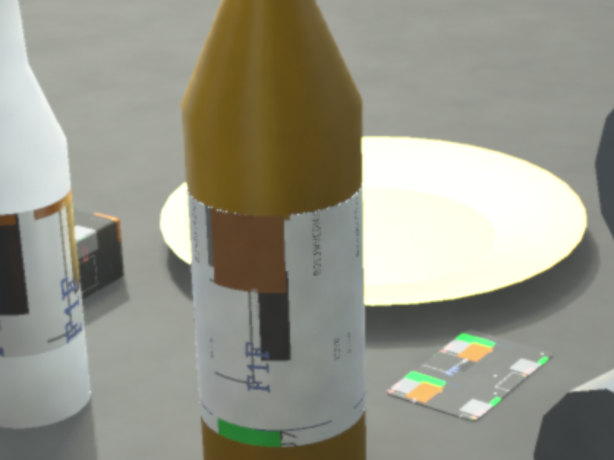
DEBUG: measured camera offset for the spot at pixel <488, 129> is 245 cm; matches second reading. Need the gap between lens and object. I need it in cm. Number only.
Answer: 245
